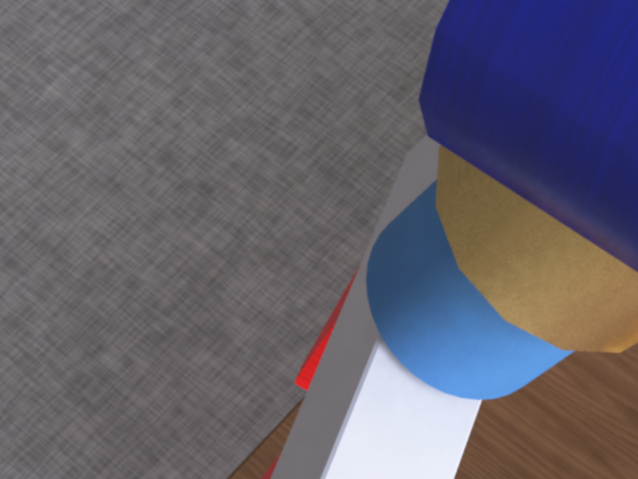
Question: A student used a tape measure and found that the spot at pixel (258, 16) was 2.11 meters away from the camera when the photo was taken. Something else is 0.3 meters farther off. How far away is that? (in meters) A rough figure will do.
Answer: 2.41 meters

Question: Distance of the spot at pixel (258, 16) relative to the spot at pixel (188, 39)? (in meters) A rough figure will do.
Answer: 0.08 meters

